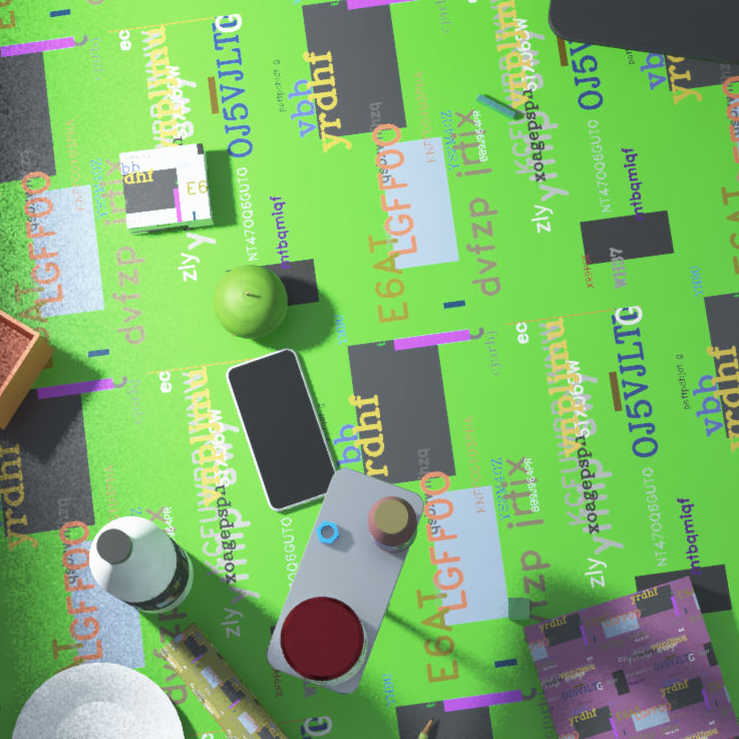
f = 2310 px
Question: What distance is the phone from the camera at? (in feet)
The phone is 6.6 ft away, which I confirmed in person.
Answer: Depth: 6.6 ft.

